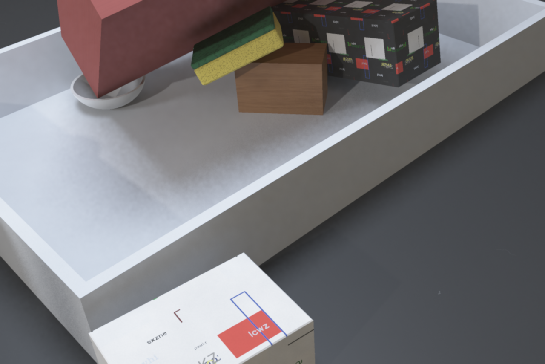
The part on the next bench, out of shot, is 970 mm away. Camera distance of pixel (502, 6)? 795 mm.
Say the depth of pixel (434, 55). 733 mm.
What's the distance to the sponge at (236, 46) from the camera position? 685 mm.
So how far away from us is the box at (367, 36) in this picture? 703 mm.
